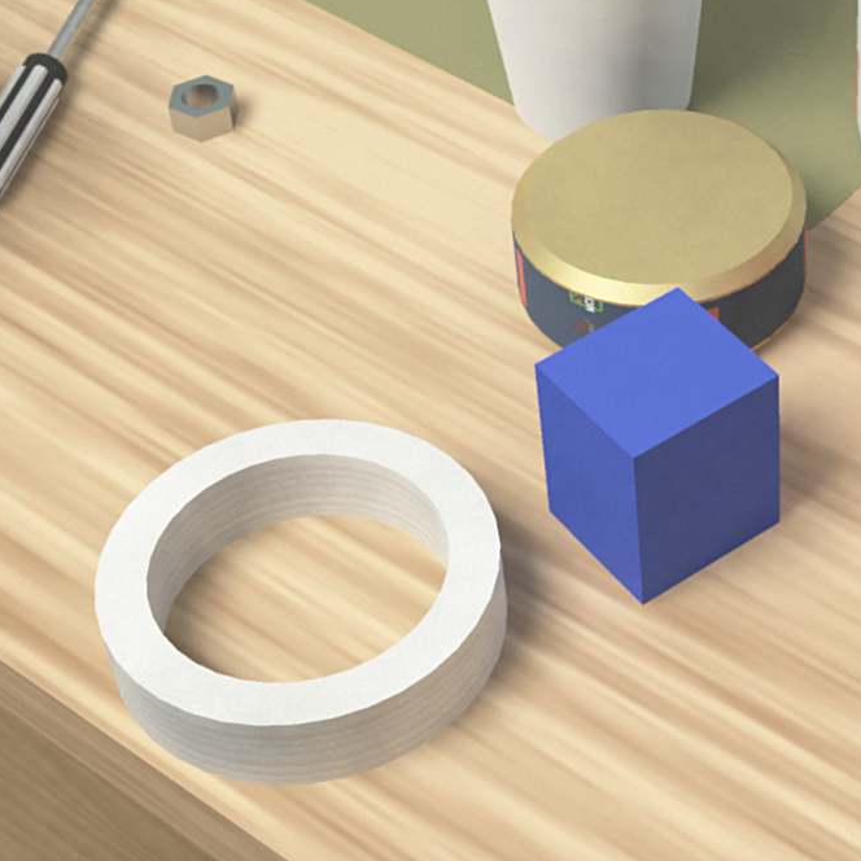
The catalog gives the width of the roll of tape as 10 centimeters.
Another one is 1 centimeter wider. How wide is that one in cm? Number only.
11
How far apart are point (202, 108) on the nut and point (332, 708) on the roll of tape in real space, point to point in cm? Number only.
26
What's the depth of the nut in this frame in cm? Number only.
78
